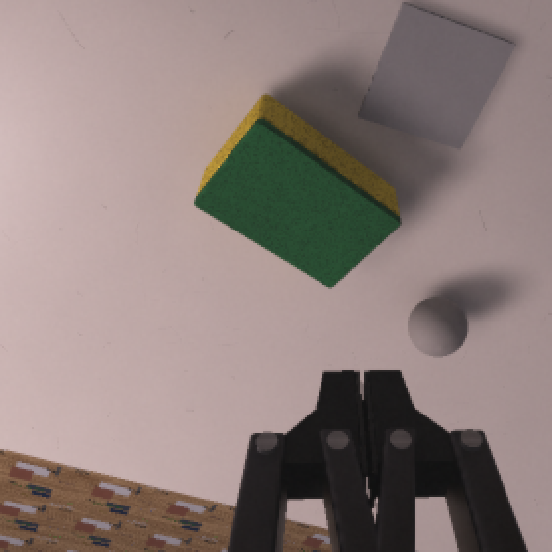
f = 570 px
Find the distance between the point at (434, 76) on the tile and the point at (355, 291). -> 6.1 in.
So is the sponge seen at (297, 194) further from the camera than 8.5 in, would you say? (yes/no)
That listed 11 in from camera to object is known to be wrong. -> Yes.
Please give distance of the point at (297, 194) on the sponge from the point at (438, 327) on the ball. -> 5.2 in.
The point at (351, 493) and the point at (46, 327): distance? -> 14.2 in.
